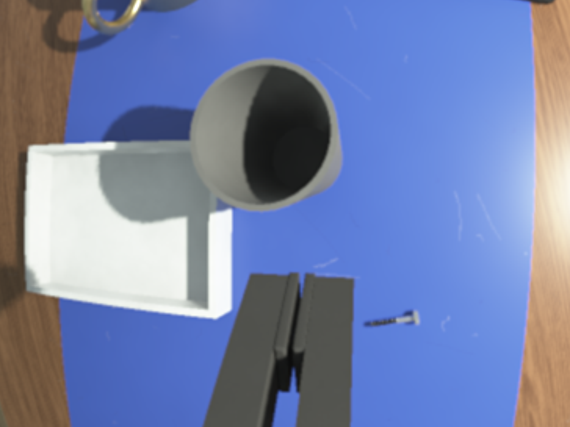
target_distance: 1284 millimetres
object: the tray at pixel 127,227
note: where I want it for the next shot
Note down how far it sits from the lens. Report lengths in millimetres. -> 337 millimetres
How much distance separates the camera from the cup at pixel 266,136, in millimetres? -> 289 millimetres
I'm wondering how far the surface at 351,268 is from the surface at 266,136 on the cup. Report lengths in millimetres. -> 101 millimetres
